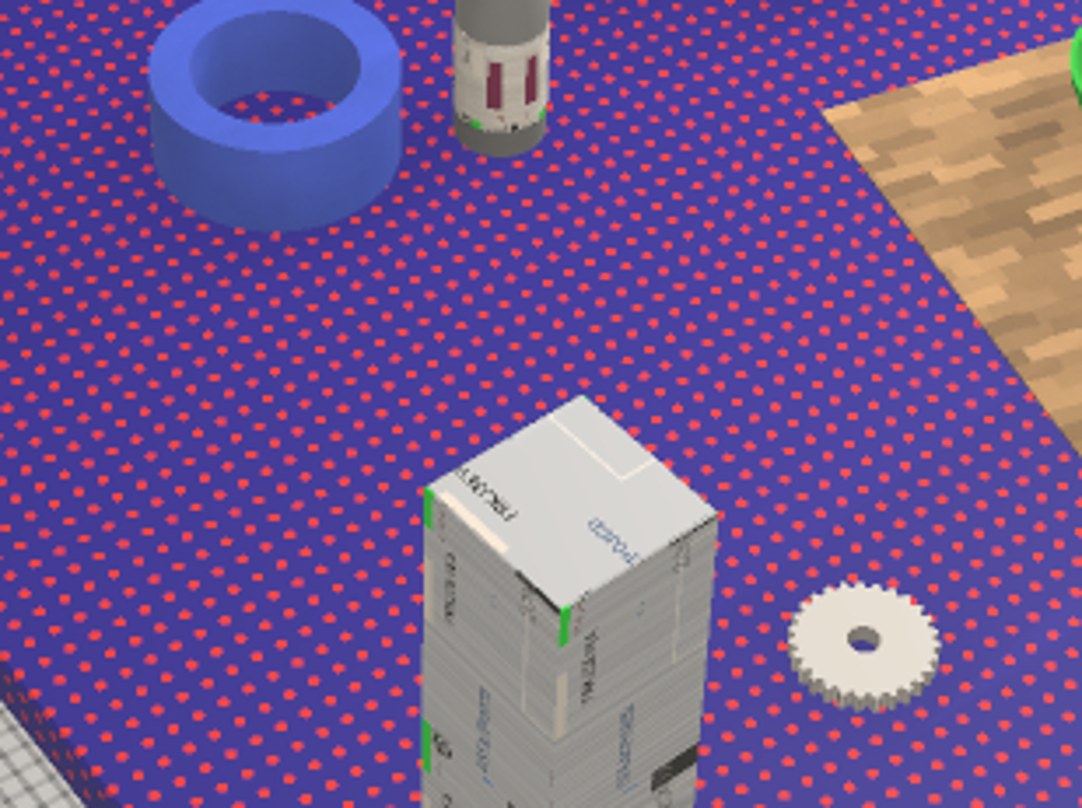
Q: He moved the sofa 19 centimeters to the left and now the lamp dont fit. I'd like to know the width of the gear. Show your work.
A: Depth ≈ 149.2 cm
Edges: (788, 633), (936, 662)
Size in pixels = √((936 - 788)² + (662 - 633)²) = 151 px
Focal length ≈ 3800 px
Physical size = depth · size in pixels / focal length = 149.2 · 151 / 3800 = 5.9 cm
